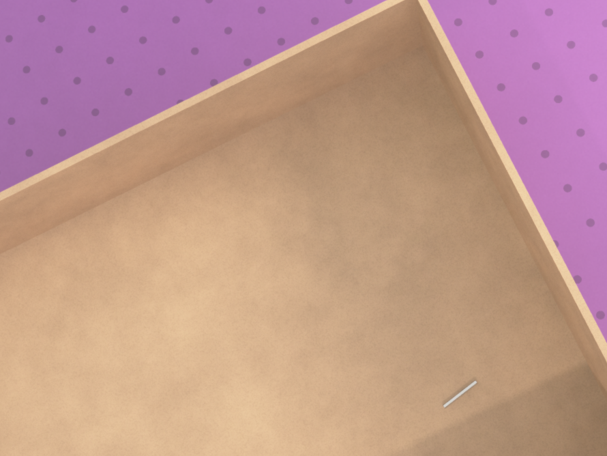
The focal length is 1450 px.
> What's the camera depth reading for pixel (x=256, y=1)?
The camera is separated from pixel (x=256, y=1) by 46.3 inches.
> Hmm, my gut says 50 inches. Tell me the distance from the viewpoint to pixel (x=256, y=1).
In camera coordinates, pixel (x=256, y=1) has a depth of 46.3 inches.
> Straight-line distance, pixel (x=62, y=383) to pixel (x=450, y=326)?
A straight line from pixel (x=62, y=383) to pixel (x=450, y=326) would be 12.1 inches long.
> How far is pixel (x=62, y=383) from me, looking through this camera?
The distance from the camera to pixel (x=62, y=383) is 44.6 inches.
